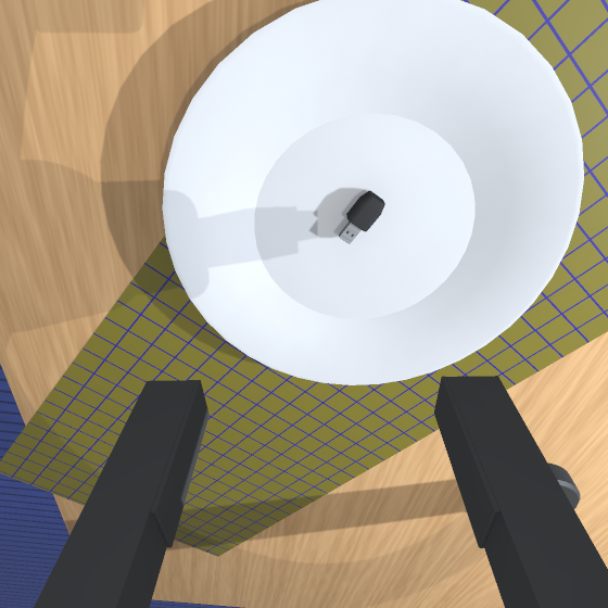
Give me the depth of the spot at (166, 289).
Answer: I'd say 27.3 centimetres.
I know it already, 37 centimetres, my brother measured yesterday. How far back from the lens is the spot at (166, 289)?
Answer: Depth: 37 centimetres.
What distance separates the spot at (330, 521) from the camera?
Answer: Depth: 61.1 centimetres.
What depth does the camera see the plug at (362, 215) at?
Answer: The camera is 30.1 centimetres from the plug at (362, 215).
